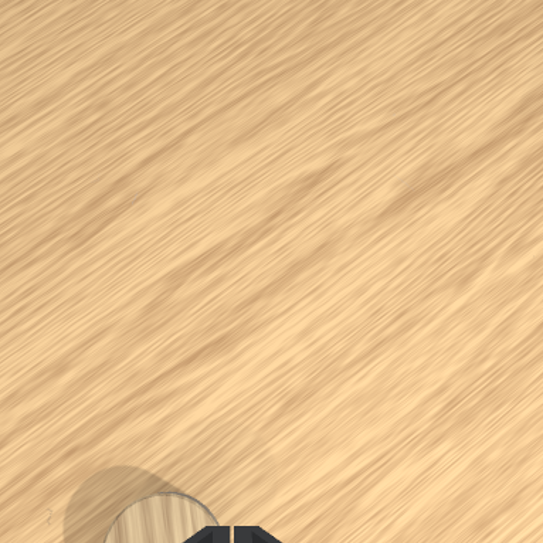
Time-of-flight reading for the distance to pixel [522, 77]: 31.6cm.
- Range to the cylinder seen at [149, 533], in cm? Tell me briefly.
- It's 23.8 cm away.
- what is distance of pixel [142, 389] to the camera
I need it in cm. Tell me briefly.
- It's 27.2 cm away.
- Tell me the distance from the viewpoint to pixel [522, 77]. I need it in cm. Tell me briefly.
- That's 31.6 cm.
